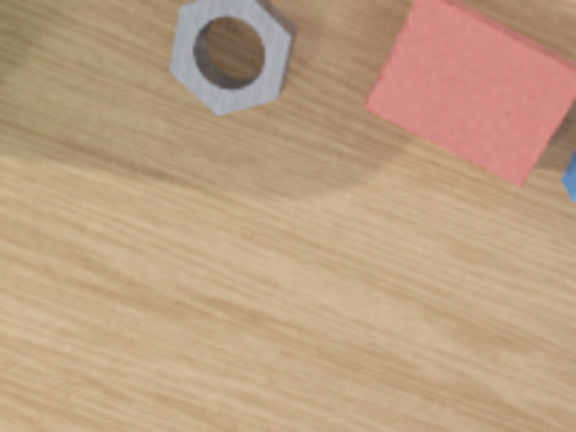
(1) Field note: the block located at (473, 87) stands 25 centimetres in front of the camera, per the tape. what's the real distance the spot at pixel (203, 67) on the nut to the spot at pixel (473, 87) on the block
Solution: 8.2 centimetres
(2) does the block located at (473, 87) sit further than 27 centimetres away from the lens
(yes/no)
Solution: no
